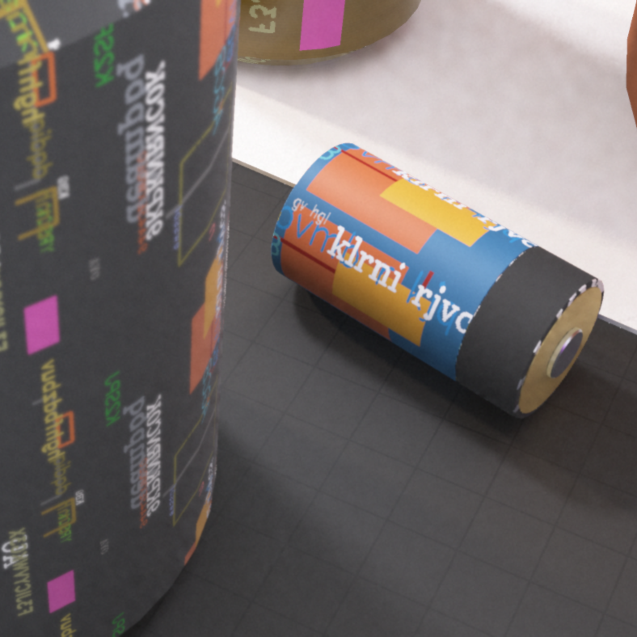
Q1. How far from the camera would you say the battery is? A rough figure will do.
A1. 10 in

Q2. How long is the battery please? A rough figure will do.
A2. 2 in

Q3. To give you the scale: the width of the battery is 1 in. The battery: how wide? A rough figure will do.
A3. 1 in

